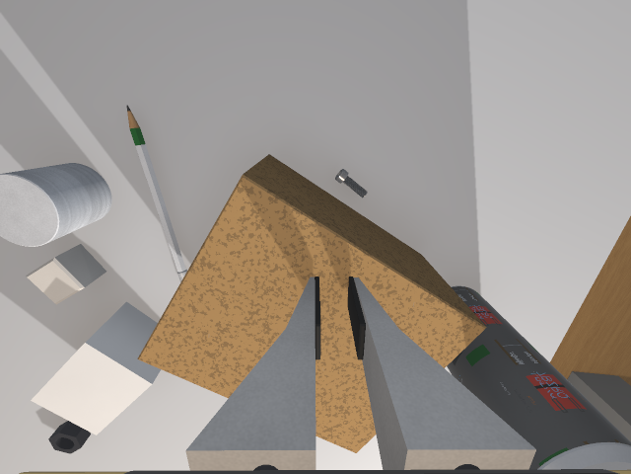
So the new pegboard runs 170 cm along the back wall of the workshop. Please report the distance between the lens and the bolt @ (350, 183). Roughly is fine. 20 cm
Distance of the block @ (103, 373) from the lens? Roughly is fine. 20 cm
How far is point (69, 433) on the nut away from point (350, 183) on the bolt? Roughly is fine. 35 cm
